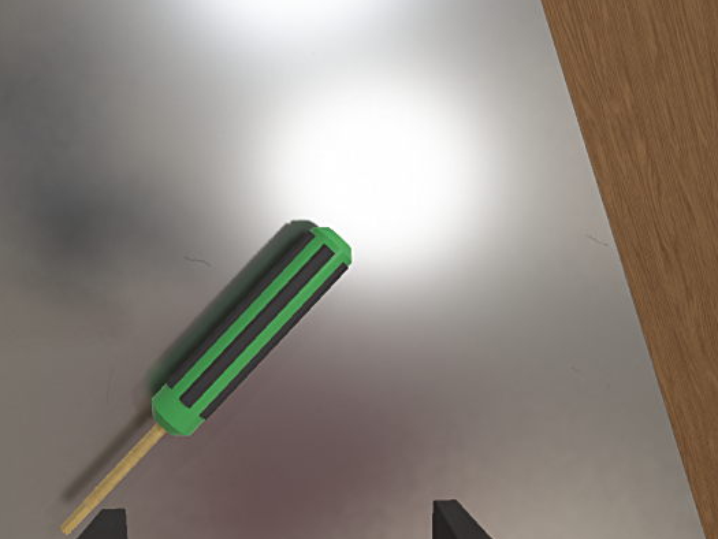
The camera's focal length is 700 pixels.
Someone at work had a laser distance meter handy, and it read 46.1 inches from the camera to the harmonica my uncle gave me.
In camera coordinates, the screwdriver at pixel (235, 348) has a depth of 7.8 inches.
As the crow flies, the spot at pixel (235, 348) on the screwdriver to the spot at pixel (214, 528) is 2.8 inches.
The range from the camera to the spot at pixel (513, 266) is 9.7 inches.
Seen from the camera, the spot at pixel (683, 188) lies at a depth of 58 inches.
